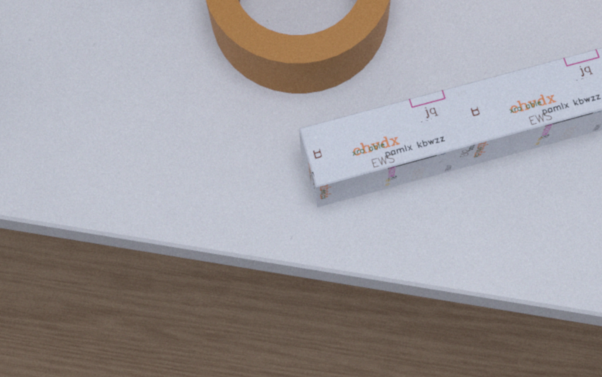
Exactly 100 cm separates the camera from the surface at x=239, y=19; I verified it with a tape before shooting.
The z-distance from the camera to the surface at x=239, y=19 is 100 cm.
